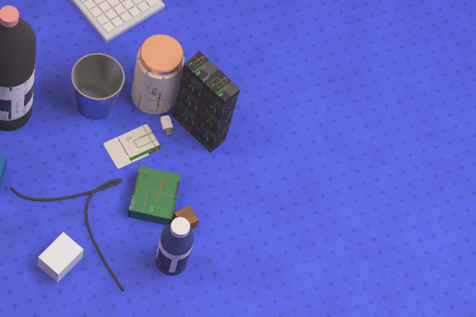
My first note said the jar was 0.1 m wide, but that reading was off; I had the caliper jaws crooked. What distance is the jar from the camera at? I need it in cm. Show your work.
Physical span ~ 7.6 cm
Edges: (135, 69), (180, 78)
Span in the image = sqrt((180 - 135)**2 + (78 - 69)**2) = 46 px
Focal length ~ 1610 px
Depth = focal length * physical span / span in the image = 1610 * 7.6 / 46 = 266.0 cm
